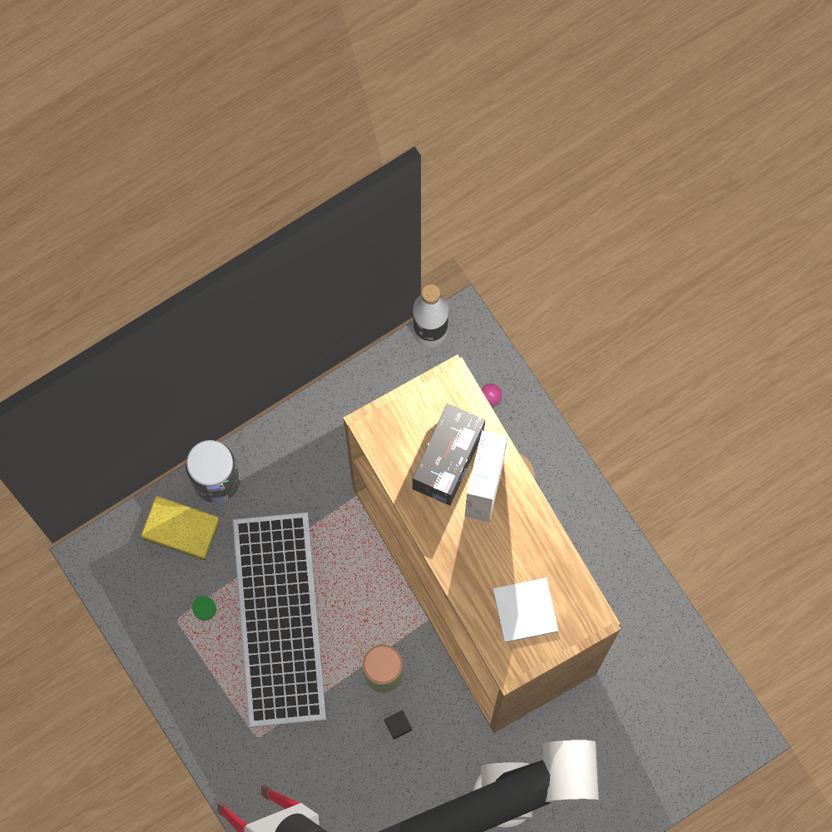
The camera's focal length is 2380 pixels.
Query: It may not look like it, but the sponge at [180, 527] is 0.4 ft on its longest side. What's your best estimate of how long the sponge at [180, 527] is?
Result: 0.4 ft.
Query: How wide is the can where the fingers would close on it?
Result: 0.2 ft.
